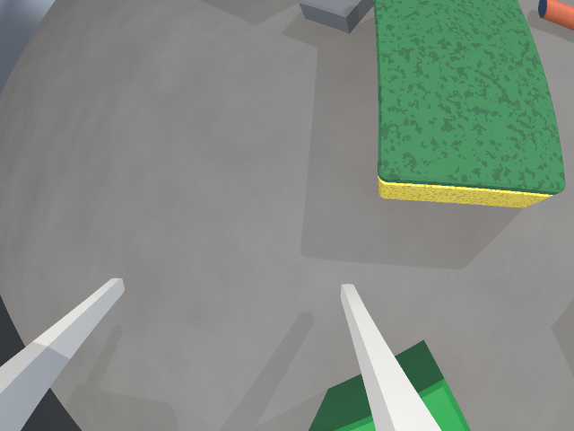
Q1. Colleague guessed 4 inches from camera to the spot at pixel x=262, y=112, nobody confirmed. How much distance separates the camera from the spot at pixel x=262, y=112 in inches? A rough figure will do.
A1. 5 inches

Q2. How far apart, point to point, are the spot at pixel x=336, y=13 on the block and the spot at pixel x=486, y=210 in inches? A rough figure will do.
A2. 4 inches

